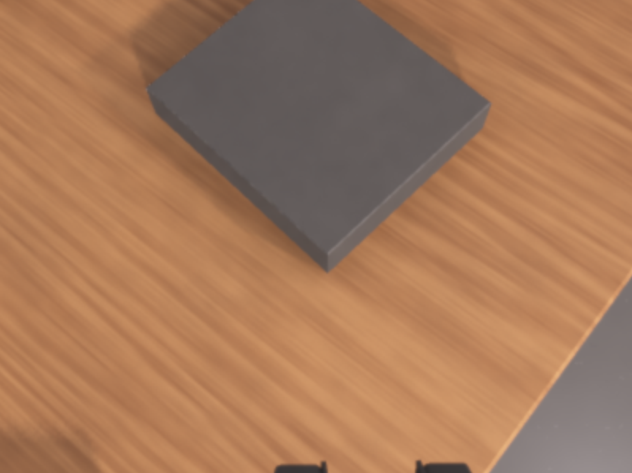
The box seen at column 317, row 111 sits 38.5 centimeters from the camera.
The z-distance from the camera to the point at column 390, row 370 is 35.8 centimeters.
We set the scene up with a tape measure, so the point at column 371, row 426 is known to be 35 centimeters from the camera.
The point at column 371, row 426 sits 35 centimeters from the camera.
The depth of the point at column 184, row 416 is 35.3 centimeters.
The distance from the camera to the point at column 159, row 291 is 37.7 centimeters.
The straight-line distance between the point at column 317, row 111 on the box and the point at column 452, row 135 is 6.7 centimeters.
